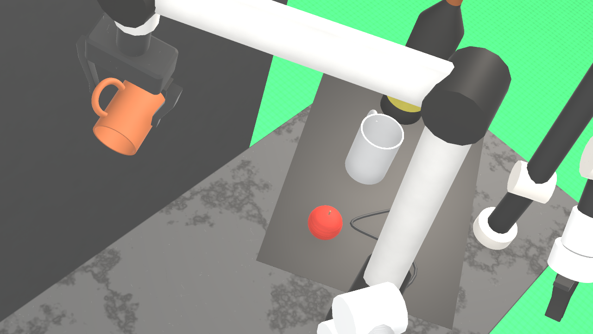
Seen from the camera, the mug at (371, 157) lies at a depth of 140 centimetres.
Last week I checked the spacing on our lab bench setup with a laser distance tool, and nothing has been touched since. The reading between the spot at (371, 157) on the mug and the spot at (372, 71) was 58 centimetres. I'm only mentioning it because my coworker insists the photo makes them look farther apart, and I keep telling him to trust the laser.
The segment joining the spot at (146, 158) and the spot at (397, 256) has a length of 96 centimetres.
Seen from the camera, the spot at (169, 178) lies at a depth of 205 centimetres.
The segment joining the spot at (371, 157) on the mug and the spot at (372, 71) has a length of 58 centimetres.
